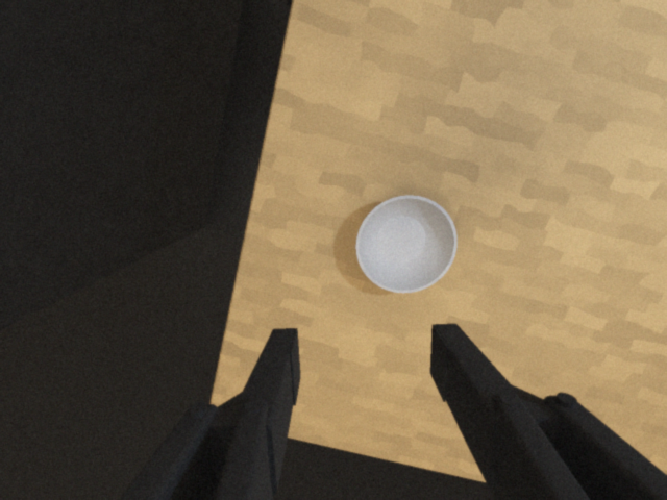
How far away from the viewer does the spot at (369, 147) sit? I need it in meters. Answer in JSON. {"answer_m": 0.332}
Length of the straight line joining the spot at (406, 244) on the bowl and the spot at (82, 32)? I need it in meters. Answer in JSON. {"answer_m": 0.578}
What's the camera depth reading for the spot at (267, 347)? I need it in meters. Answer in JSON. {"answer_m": 0.123}
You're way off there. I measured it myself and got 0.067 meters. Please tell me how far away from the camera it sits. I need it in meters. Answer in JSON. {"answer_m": 0.067}
